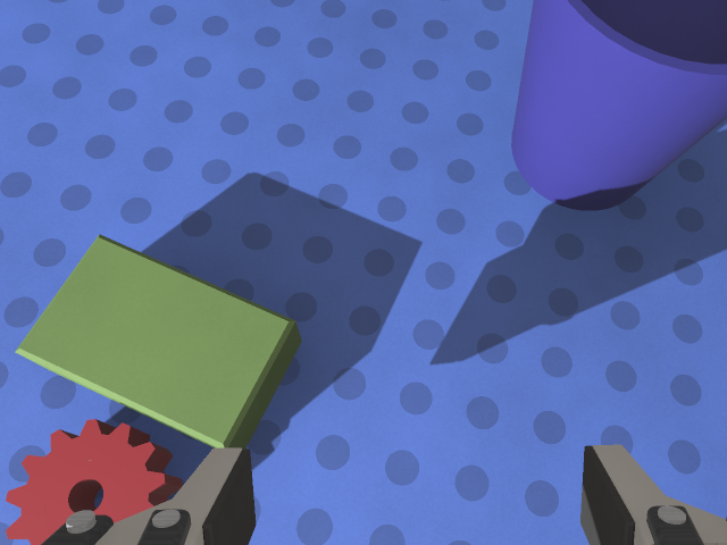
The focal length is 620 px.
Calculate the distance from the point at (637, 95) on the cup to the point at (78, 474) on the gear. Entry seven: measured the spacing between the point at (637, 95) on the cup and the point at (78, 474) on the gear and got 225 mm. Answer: 225 mm.
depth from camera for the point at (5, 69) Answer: Around 313 mm.
